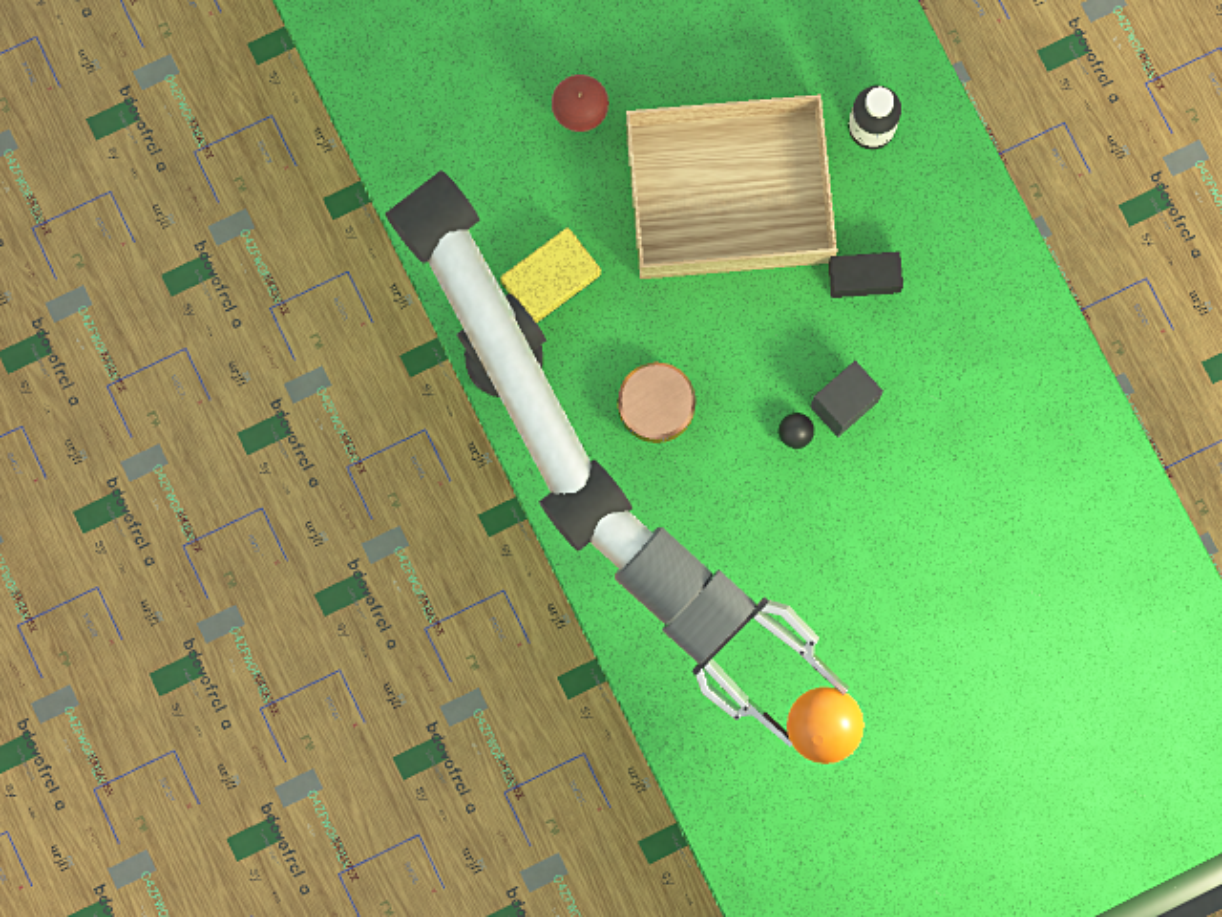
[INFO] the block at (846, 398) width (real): 0.2 ft.
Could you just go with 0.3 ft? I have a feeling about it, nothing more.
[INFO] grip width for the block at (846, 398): 0.2 ft.
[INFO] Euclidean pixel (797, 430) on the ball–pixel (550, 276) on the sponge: 1 ft.
